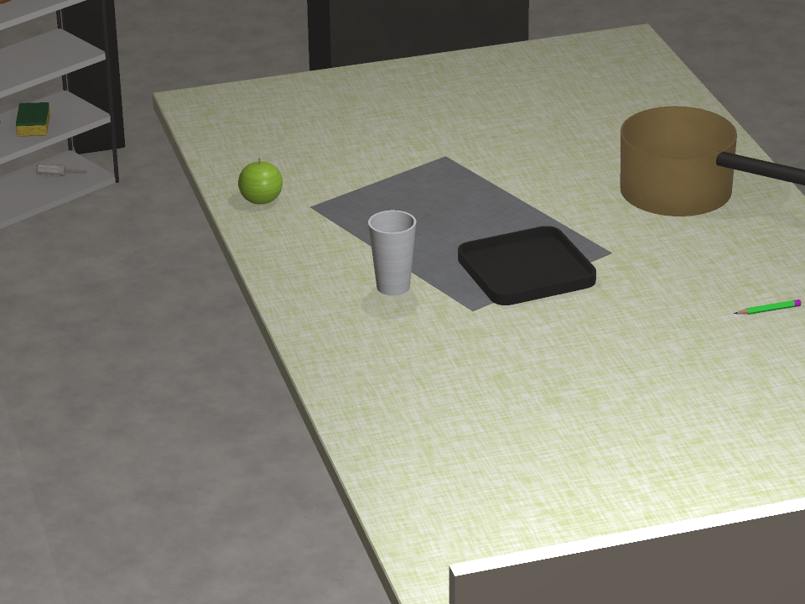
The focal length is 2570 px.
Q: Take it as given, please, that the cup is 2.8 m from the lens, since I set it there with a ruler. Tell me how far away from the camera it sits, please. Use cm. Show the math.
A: Depth ≈ 280.0 cm, as given
No estimate is needed, so the answer is 280.0 cm.
